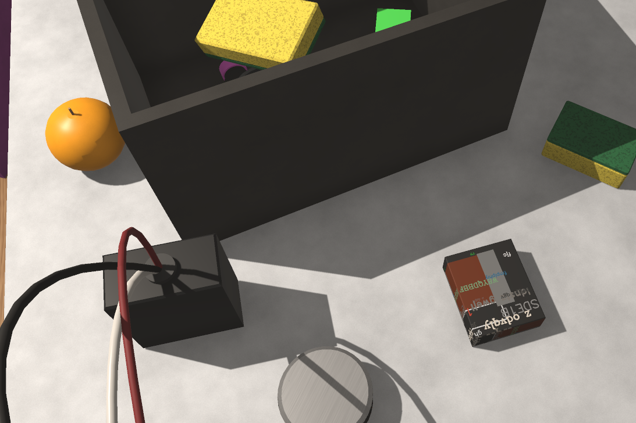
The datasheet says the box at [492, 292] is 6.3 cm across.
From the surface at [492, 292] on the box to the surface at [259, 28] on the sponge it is 29.3 cm.
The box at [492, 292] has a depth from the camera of 54.4 cm.
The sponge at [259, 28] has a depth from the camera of 56.3 cm.
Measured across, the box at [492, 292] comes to 6.3 cm.
